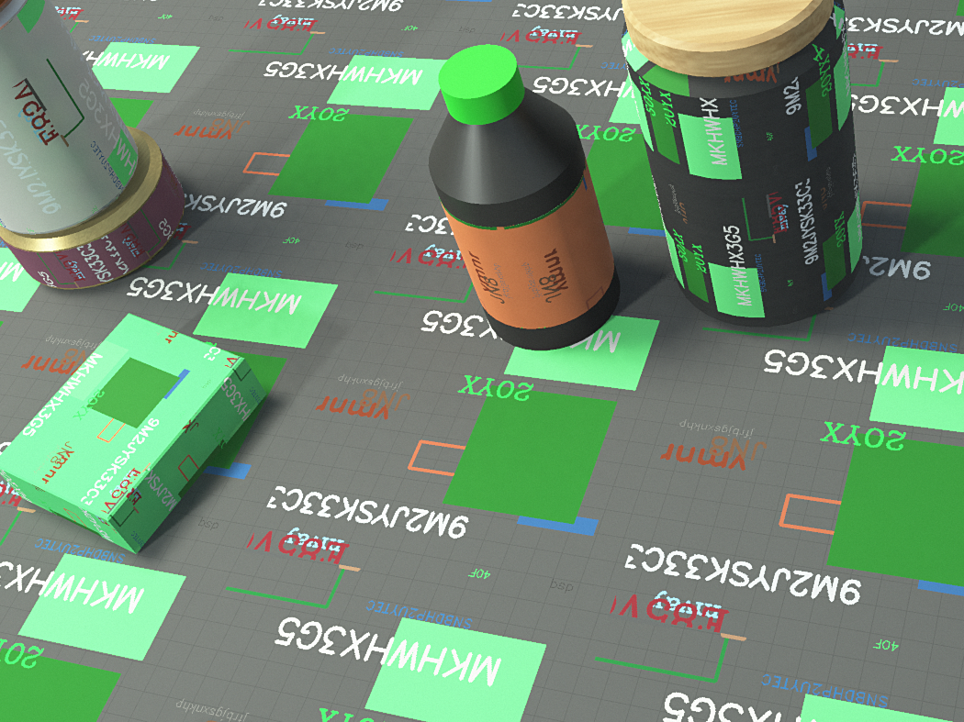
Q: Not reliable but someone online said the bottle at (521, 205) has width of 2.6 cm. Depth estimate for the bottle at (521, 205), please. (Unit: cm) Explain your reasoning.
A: Actual size ~ 5.8 cm
Edges: (448, 220), (589, 173)
Size in the image = sqrt((589 - 448)**2 + (220 - 173)**2) = 149 px
Focal length ~ 1450 px
Depth = focal length * actual size / size in the image = 1450 * 5.8 / 149 = 56.4 cm
